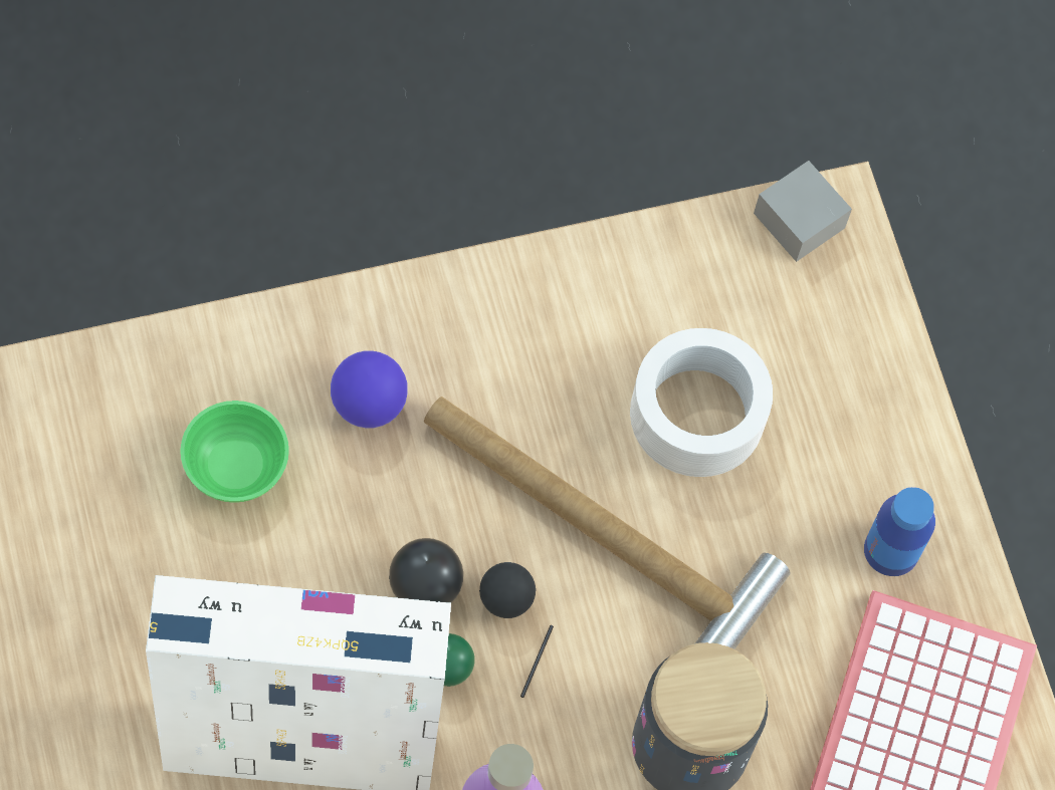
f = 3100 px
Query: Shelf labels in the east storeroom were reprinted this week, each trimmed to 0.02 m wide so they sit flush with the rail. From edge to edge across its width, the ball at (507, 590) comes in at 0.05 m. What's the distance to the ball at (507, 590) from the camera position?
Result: approximately 2.8 m
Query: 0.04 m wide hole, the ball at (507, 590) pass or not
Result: no
